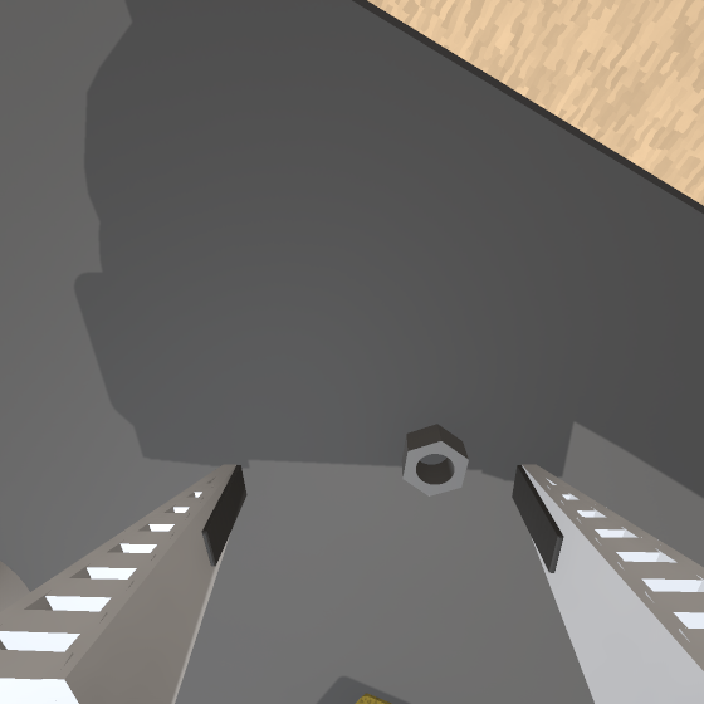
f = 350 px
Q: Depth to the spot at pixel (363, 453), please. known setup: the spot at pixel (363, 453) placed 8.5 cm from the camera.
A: The depth is 8.5 cm.
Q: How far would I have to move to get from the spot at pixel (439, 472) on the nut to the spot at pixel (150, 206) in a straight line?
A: It comes to 8.4 cm.
